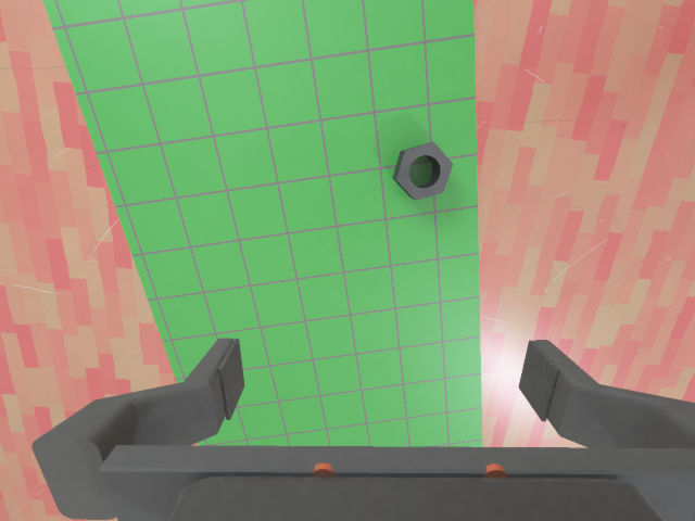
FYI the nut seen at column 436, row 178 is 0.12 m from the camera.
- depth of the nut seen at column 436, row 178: 0.12 m
